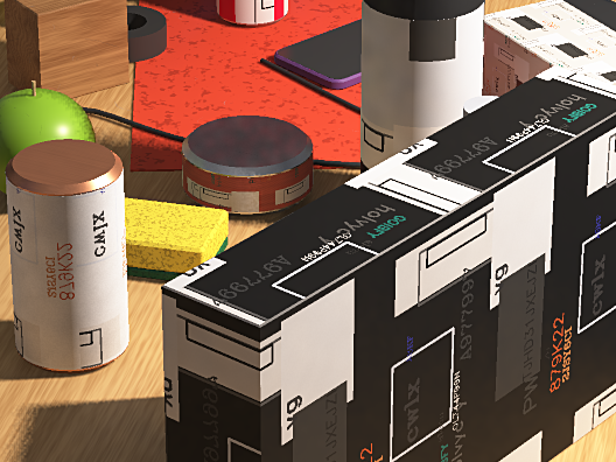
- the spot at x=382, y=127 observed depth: 5.4 feet
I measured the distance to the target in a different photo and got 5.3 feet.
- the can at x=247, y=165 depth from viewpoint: 5.6 feet
